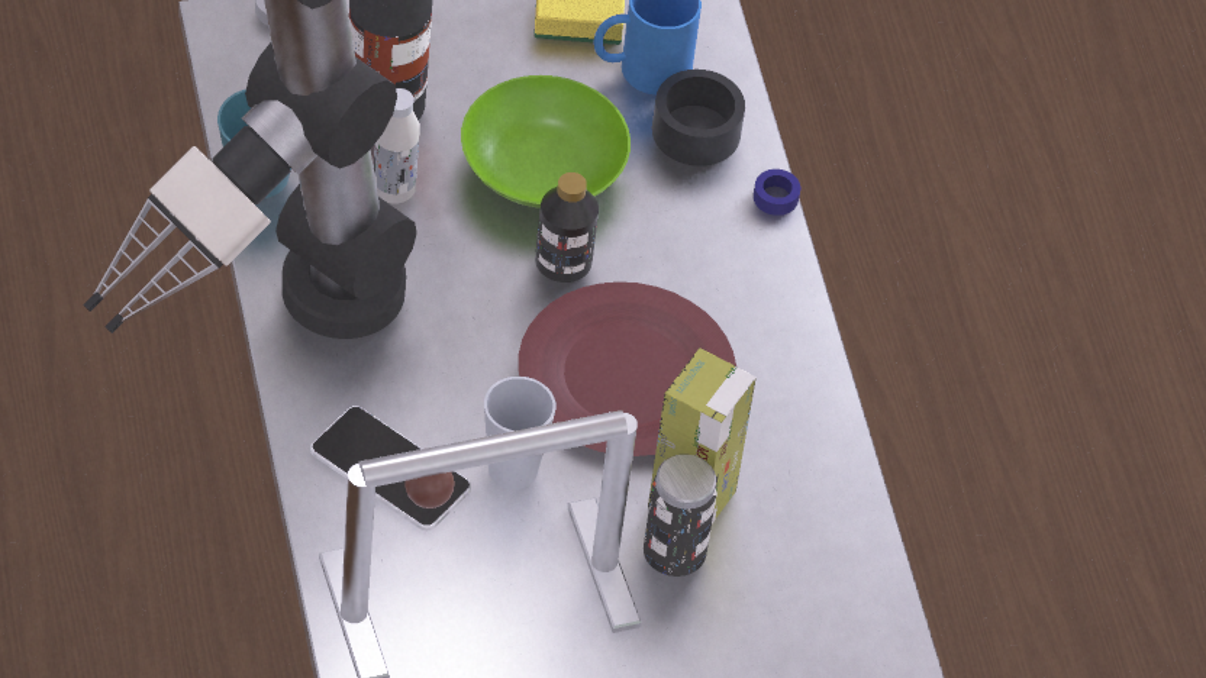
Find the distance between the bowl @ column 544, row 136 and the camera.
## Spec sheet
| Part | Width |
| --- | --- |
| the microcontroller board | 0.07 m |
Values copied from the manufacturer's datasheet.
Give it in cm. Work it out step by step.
Real span ≈ 17.9 cm
Opposite edges: (465, 156), (625, 122)
Span in the image = √((625 - 465)² + (156 - 122)²) = 164 px
Focal length ≈ 4380 px
Depth = focal length × real span / span in the image = 4380 × 17.9 / 164 = 478.1 cm
